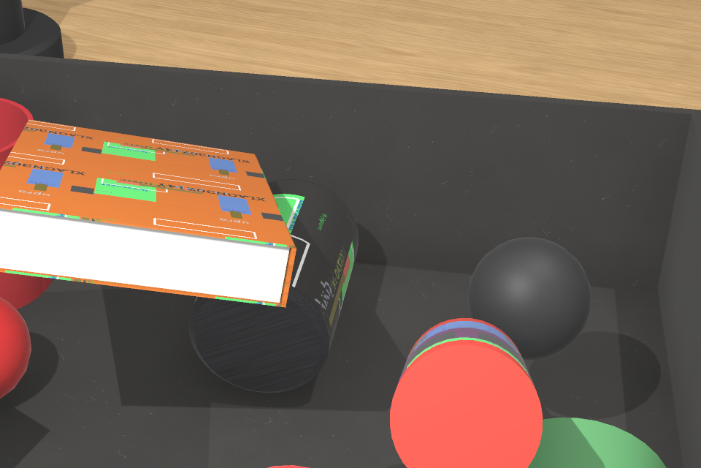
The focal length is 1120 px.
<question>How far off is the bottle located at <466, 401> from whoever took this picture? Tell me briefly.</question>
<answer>Depth: 37.6 centimeters.</answer>
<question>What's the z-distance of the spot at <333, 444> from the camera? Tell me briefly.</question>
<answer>I'd say 55.9 centimeters.</answer>
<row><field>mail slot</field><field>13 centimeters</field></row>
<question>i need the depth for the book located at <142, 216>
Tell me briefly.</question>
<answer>It's 46.1 centimeters away.</answer>
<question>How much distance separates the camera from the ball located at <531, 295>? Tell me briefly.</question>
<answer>It's roughly 49 centimeters from the lens.</answer>
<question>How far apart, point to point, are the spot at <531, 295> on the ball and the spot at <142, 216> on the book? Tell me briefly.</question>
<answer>I get 17.1 centimeters.</answer>
